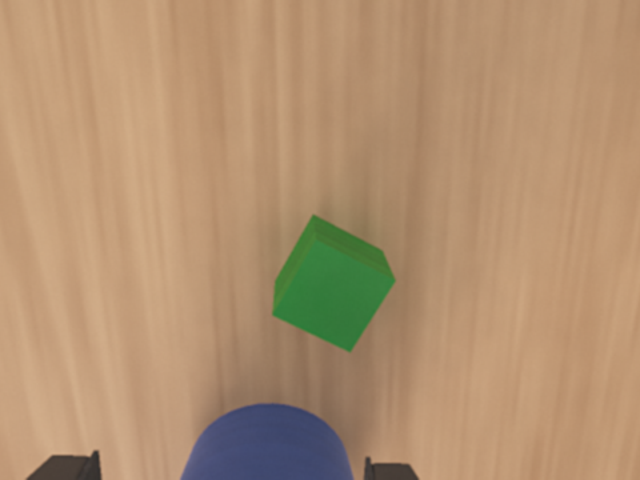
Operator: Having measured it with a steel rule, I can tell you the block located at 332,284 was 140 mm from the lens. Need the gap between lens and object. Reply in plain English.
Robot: The camera is 140 mm from the block located at 332,284.
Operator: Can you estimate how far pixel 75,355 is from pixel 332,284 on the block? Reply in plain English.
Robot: I get 83 mm.
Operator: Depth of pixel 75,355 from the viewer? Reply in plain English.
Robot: 168 mm from the camera.
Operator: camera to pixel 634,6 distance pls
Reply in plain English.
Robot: 144 mm.
